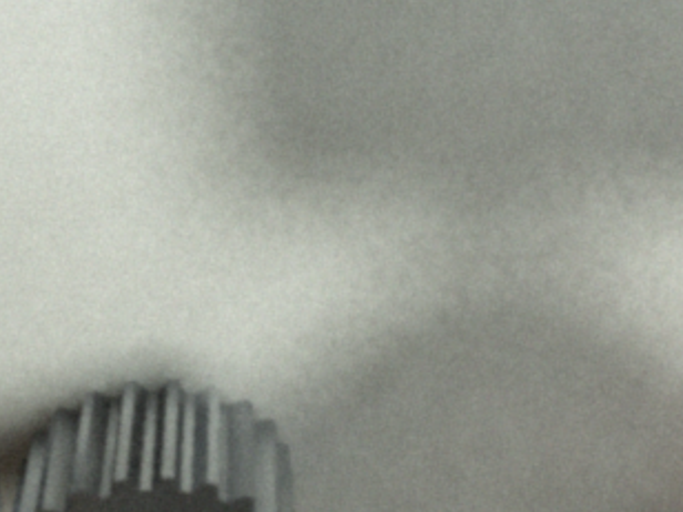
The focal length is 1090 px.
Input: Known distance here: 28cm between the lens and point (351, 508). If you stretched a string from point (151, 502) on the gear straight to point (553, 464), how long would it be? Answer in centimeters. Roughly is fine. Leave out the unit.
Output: 10
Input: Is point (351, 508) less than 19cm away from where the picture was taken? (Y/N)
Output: N
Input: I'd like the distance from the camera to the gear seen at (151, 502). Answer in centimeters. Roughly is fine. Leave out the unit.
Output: 23
